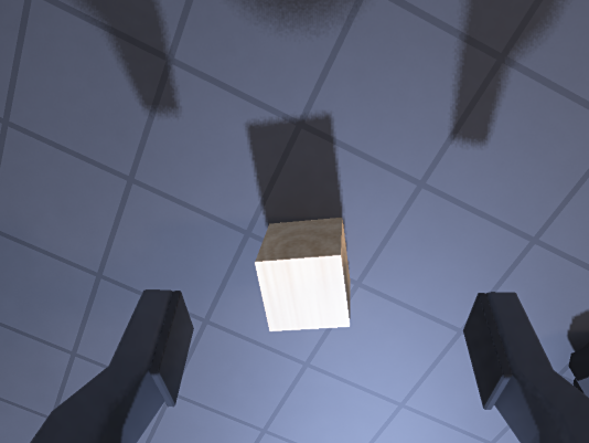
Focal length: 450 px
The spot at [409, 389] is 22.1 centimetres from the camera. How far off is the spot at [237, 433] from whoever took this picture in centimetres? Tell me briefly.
Depth: 24.8 centimetres.

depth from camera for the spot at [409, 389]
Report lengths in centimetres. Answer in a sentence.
The stated value is 22.1 centimetres.

